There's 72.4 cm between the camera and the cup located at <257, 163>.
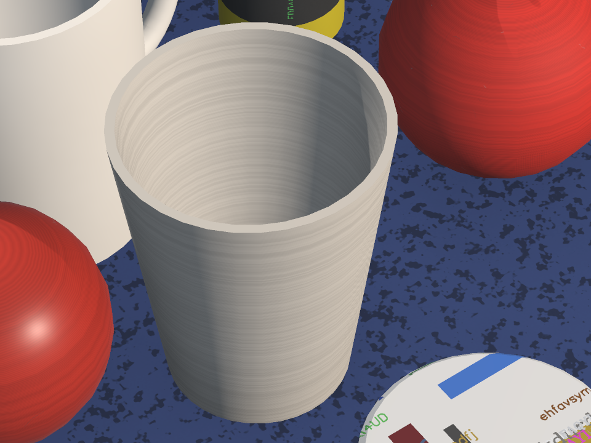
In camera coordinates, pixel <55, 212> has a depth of 74 cm.
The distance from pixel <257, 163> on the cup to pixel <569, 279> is 11.5 cm.
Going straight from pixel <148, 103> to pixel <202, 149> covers 3.4 cm.
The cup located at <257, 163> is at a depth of 72.4 cm.
